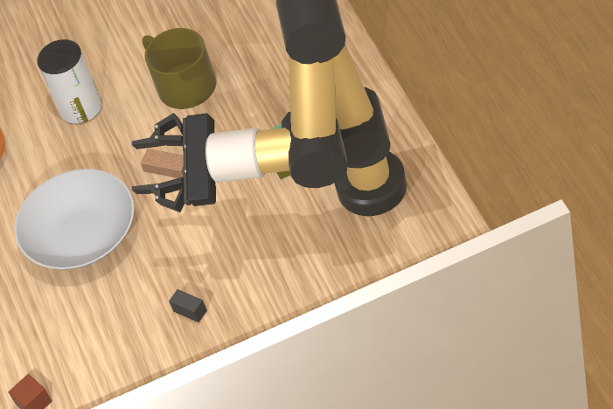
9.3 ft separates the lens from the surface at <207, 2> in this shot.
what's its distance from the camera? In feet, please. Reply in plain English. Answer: I'll go with the given 9.3 ft.
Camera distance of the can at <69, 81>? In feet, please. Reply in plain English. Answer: Depth: 8.7 ft.
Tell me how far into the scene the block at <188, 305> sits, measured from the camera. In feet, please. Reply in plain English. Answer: Depth: 8 ft.
